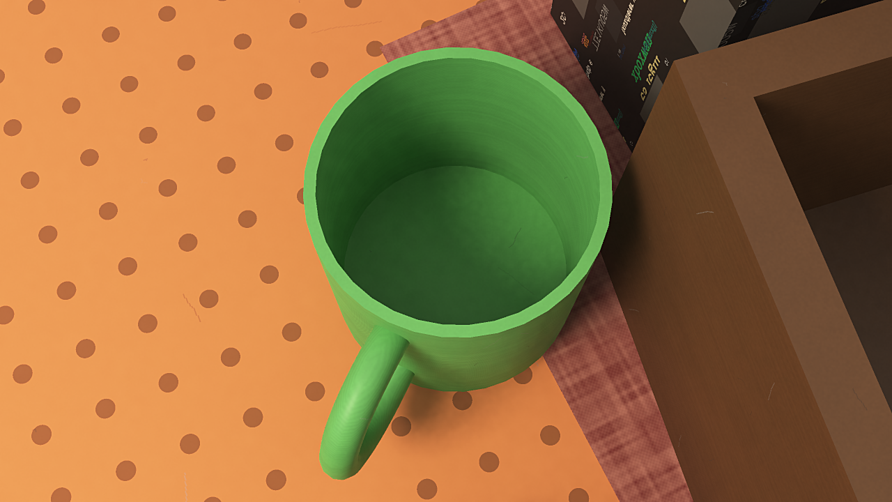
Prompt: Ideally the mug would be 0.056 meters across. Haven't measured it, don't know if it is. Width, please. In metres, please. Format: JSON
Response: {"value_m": 0.066}

